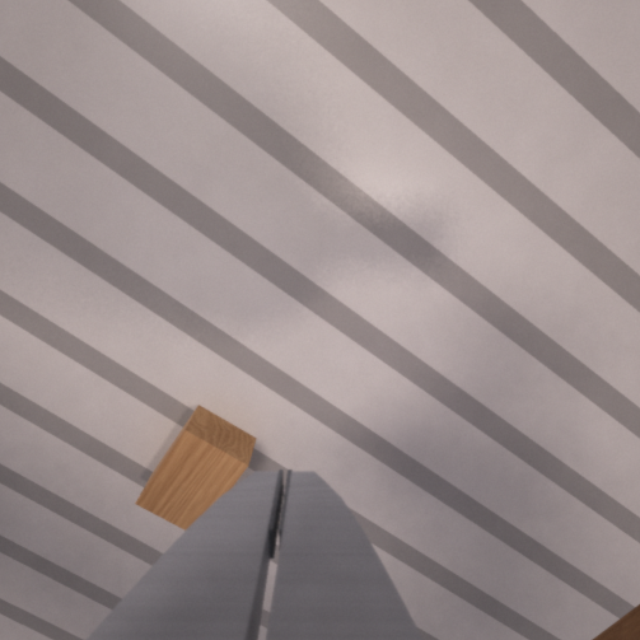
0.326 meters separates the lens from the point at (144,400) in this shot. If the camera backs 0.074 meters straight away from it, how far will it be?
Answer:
0.4 meters
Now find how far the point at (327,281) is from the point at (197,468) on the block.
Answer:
roughly 0.138 meters
